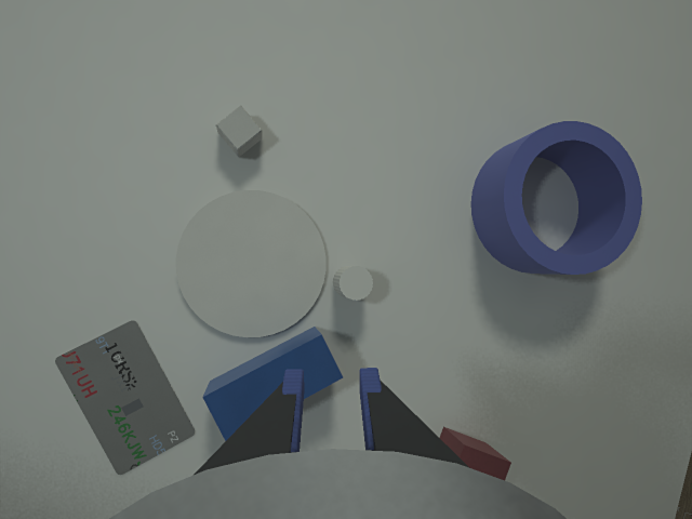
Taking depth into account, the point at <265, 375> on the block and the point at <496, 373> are 18 cm apart.
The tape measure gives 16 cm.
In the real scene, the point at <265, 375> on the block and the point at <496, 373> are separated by 16 cm, point to point.
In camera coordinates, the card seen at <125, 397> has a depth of 28 cm.
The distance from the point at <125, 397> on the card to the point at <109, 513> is 7 cm.
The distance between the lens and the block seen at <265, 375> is 26 cm.
